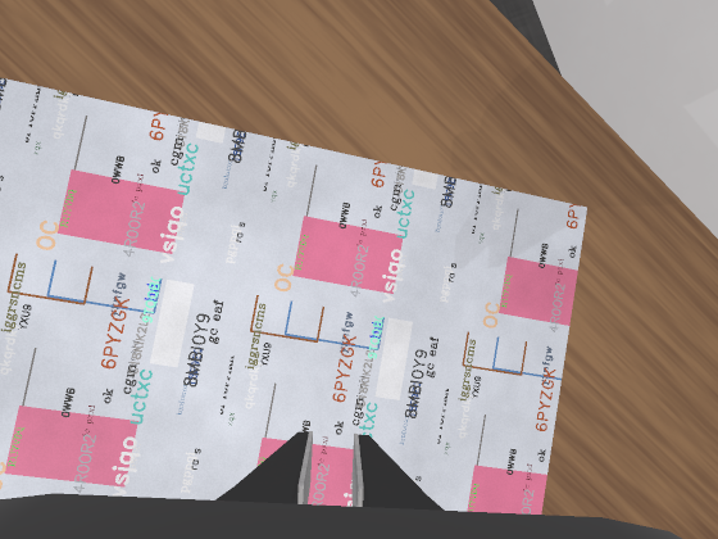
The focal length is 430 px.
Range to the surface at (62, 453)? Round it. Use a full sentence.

The distance between the lens and the surface at (62, 453) is 19 centimetres.

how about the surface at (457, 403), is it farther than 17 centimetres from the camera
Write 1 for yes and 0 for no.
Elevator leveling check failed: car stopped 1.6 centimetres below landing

1

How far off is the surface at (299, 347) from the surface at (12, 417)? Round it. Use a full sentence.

Between the surface at (12, 417) and the surface at (299, 347), the distance is 13 centimetres.

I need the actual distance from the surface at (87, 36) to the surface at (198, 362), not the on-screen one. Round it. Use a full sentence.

The segment joining the surface at (87, 36) and the surface at (198, 362) has a length of 16 centimetres.

